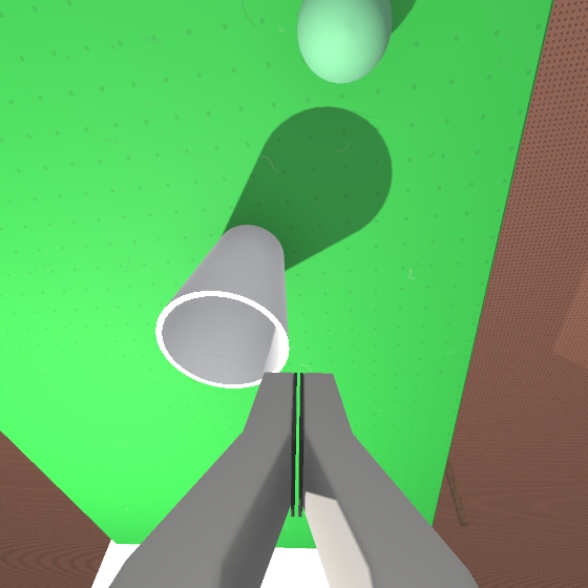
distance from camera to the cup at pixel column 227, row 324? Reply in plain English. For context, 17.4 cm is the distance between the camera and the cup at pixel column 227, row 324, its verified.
17.4 cm, as you mentioned.

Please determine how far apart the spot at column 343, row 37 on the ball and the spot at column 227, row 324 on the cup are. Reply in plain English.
I get 12.2 cm.

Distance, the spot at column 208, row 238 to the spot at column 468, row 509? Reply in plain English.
Straight line: 195.9 cm.

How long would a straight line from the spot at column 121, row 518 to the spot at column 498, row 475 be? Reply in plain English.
I get 153.8 cm.

